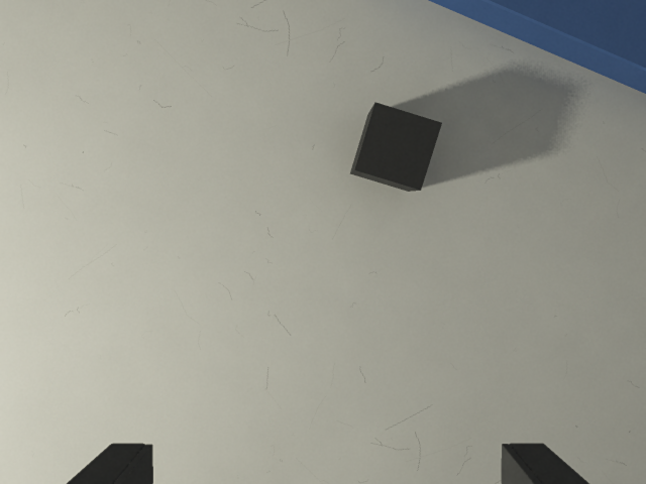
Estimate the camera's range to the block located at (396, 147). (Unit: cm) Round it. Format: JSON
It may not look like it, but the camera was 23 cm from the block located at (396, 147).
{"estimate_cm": 23}

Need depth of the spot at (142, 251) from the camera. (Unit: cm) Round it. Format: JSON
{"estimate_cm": 27}

